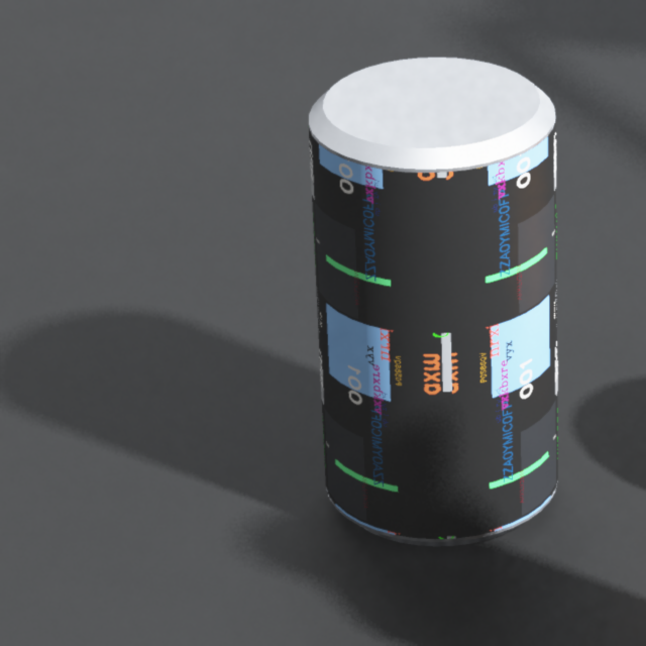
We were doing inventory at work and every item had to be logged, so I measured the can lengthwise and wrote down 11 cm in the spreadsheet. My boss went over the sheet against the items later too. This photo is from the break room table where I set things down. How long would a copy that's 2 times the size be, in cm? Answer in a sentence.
That would be 22 cm.

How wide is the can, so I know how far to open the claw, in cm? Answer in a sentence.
Measured across, the can comes to 5.3 cm.

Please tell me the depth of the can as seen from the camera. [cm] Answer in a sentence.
Along the camera's viewing axis, the can is 68.8 cm out.

